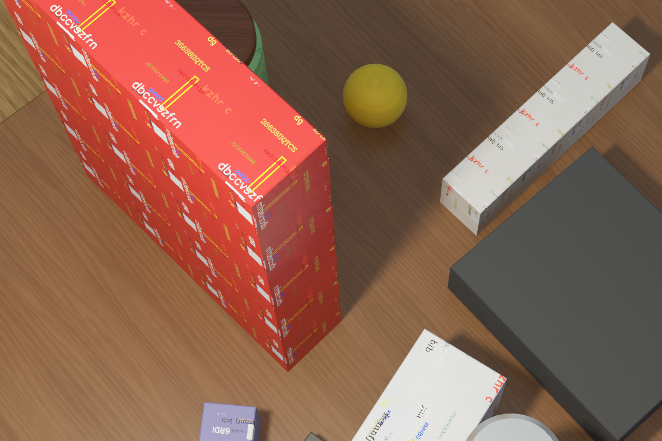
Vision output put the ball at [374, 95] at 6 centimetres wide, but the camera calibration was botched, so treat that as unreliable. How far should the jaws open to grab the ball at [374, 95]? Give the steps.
Depth ≈ 108.4 cm
Opposite edges: (343, 95), (406, 95)
Span in pixels = 406 − 343 = 63 px
Focal length ≈ 1450 px
True span = depth × span in pixels / focal length = 108.4 × 63 / 1450 = 4.7 cm
